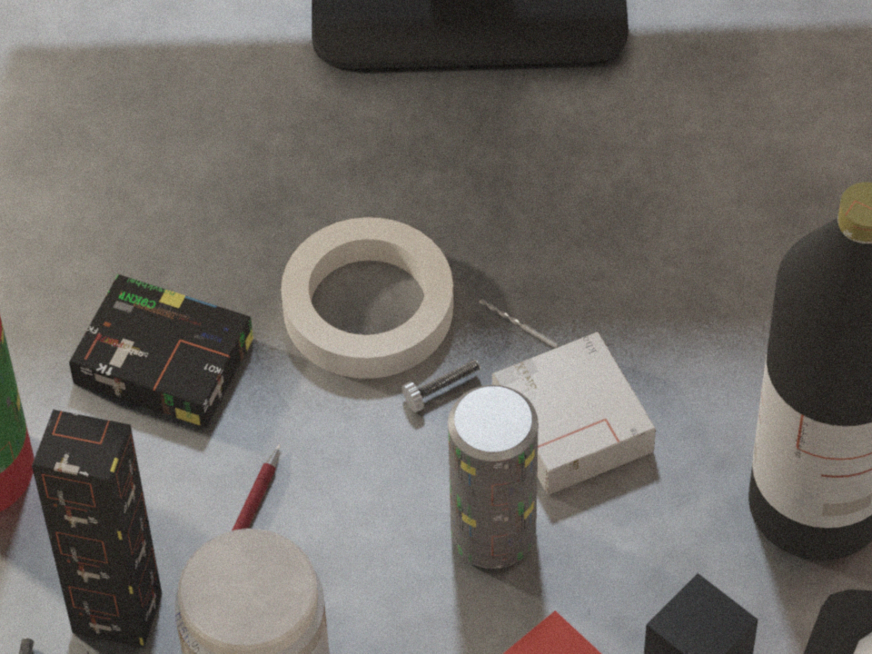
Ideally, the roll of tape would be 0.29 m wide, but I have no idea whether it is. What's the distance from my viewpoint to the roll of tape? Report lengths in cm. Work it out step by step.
Real size ≈ 11.0 cm
Edge pixels: (282, 297), (452, 297)
Apparent size = 452 - 282 = 170 px
Focal length ≈ 3030 px
Distance from the camera = focal length · real size / apparent size = 3030 · 11.0 / 170 = 196.1 cm
